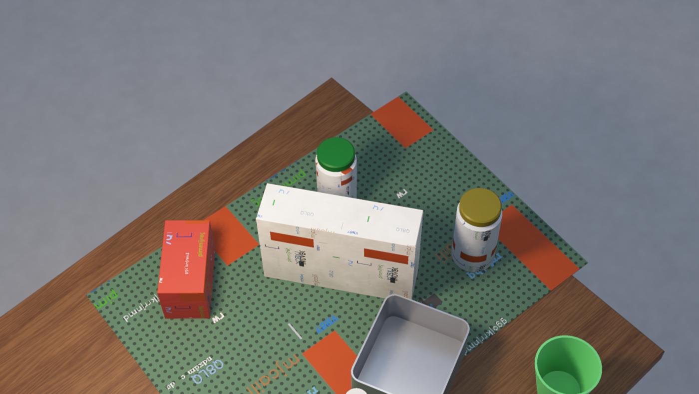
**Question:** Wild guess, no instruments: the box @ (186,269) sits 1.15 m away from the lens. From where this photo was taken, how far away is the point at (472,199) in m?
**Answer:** 1.57

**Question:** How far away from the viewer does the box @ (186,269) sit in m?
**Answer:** 1.58

